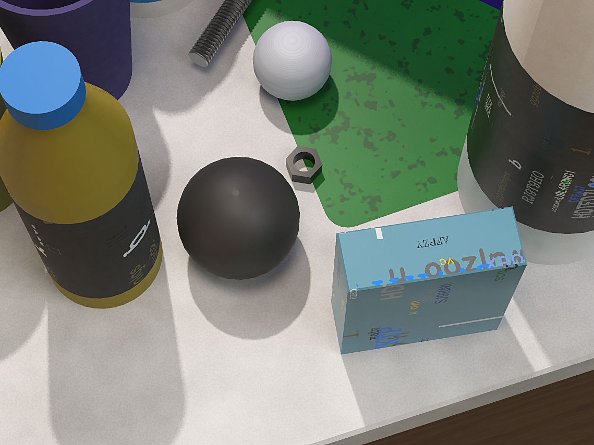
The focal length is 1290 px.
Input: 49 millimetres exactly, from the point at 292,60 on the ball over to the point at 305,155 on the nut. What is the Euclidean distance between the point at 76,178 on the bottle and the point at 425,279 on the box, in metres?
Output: It comes to 0.148 meters.
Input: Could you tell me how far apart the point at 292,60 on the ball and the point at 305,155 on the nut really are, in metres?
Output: 0.049 meters
